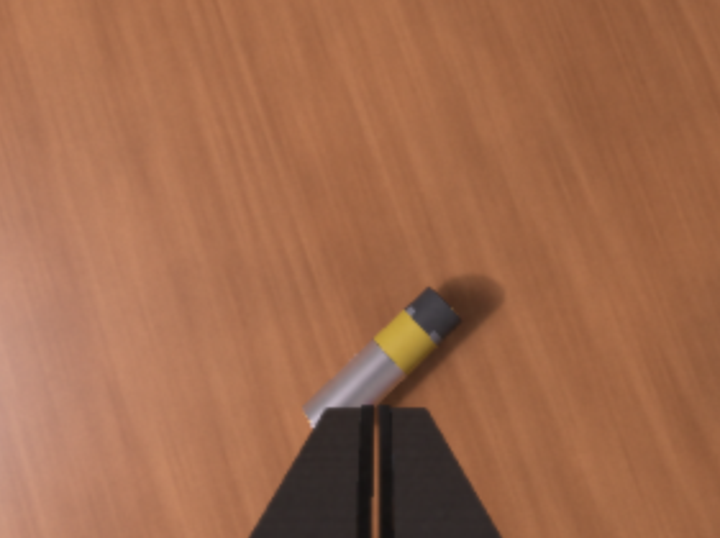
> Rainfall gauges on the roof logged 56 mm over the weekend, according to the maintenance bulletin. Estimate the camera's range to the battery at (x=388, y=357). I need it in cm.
21.7
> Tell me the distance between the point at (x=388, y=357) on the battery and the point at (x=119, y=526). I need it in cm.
9.2
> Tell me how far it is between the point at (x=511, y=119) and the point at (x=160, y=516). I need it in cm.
15.5
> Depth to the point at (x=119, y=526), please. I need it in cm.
23.2
